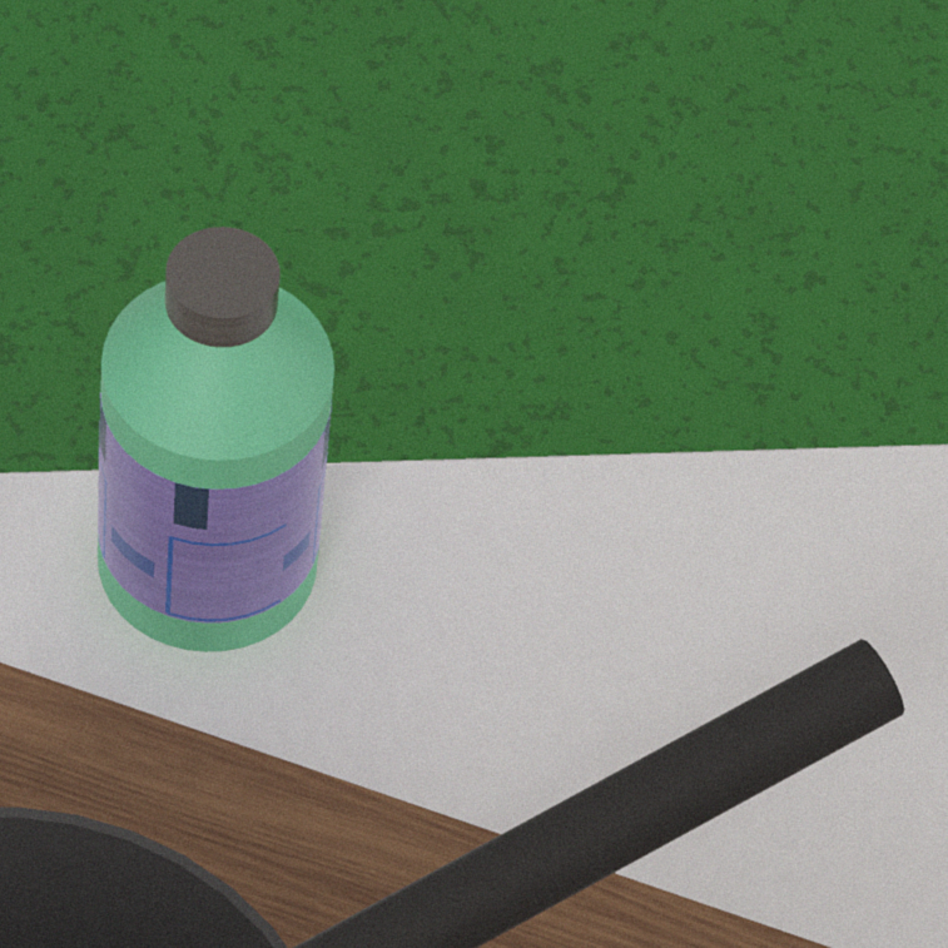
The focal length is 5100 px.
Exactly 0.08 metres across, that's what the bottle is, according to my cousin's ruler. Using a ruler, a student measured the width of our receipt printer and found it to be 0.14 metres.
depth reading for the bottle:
1.76 metres.
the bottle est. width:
0.08 metres.
